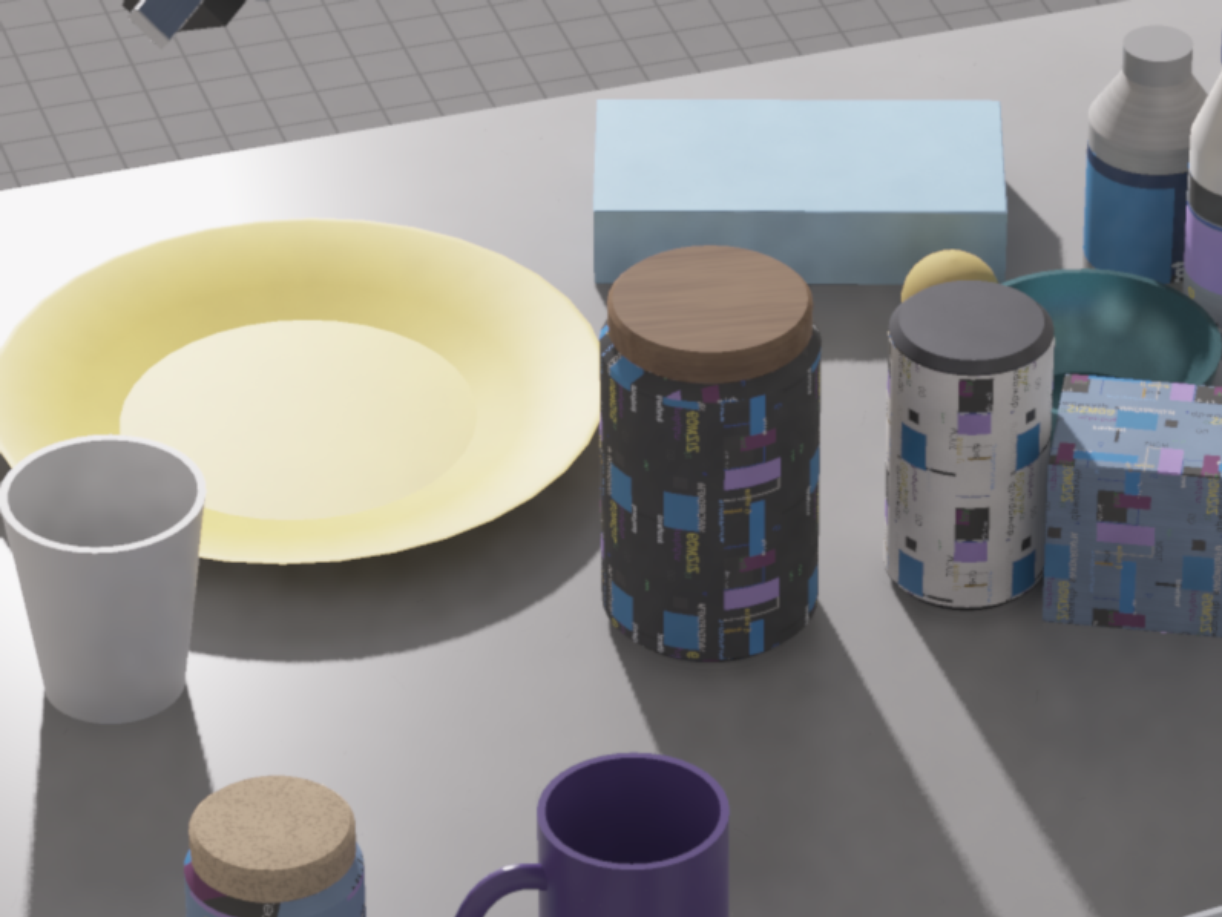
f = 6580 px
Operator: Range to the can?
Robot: 2.61 m.
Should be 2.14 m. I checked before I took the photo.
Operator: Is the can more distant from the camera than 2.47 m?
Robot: Nope.
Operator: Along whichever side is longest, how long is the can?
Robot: 0.11 m.
